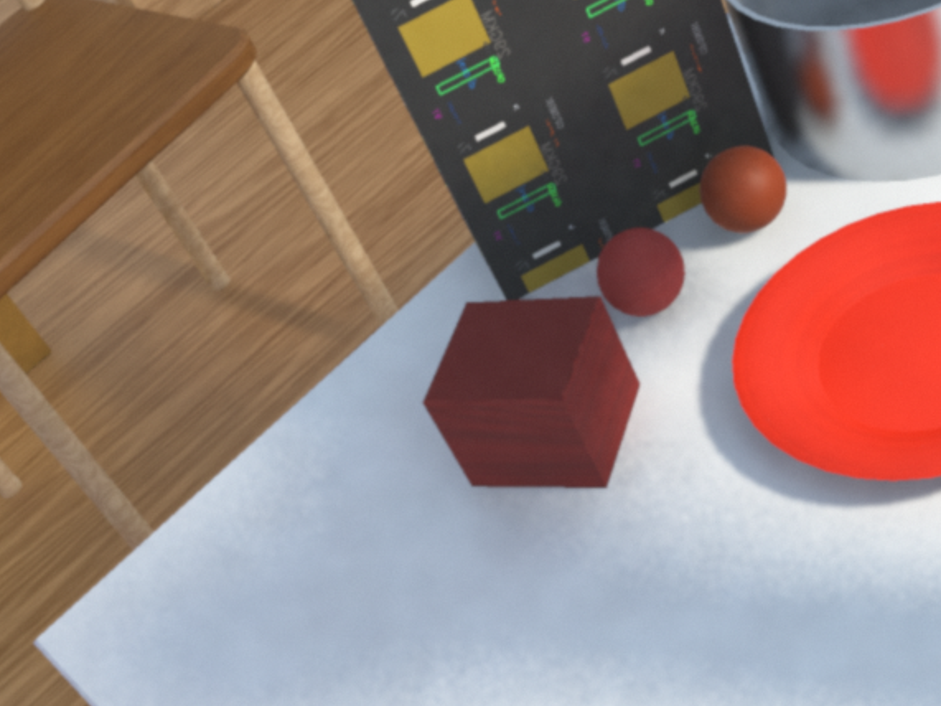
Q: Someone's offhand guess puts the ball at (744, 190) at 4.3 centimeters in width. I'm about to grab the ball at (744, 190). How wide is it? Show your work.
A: Depth ≈ 77.4 cm
Opposite edges: (701, 189), (785, 189)
Apparent size = 785 - 701 = 84 px
Focal length ≈ 1600 px
Actual size = depth × apparent size / focal length = 77.4 × 84 / 1600 = 4.1 cm
